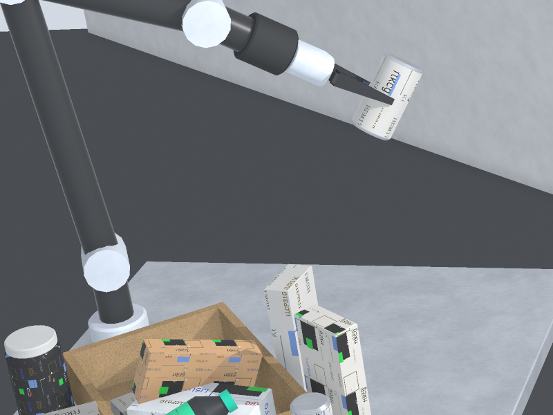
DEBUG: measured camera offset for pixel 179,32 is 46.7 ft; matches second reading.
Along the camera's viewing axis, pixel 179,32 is 46.7 ft out.
